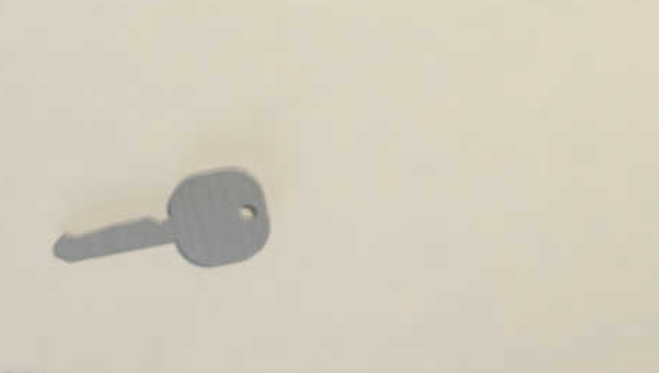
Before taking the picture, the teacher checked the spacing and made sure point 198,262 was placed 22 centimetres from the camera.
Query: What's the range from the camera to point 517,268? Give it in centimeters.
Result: Roughly 22.7 centimetres
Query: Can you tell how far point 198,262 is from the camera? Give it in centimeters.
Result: 22 centimetres
